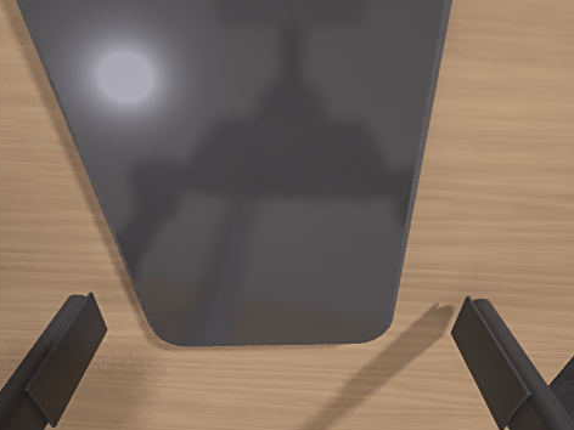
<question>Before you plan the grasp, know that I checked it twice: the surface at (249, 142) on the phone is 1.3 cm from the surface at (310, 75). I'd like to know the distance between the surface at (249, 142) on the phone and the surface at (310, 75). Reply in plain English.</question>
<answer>The segment joining the surface at (249, 142) on the phone and the surface at (310, 75) has a length of 1.3 cm.</answer>
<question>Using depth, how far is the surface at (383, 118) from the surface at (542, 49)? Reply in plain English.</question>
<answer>Going straight from the surface at (383, 118) to the surface at (542, 49) covers 2.5 cm.</answer>
